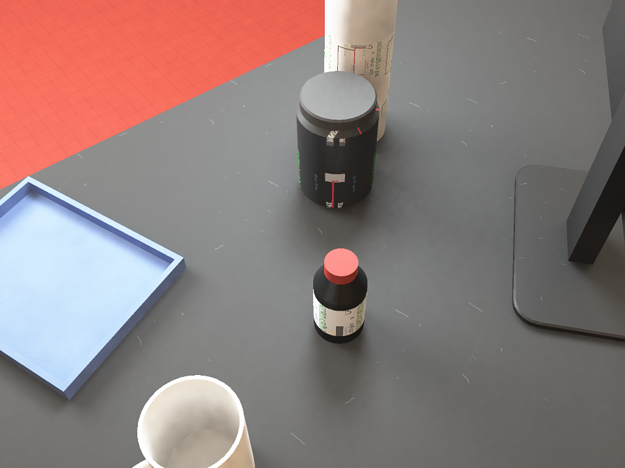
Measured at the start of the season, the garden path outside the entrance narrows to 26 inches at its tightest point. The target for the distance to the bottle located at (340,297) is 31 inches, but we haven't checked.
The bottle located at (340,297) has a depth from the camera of 24 inches.
